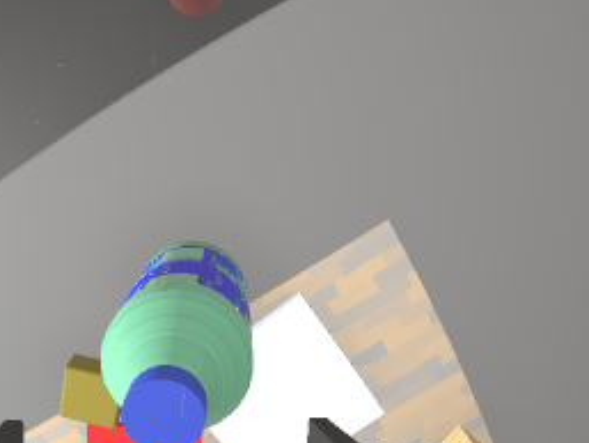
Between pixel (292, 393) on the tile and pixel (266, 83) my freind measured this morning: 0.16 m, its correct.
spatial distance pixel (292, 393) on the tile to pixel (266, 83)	0.16 m
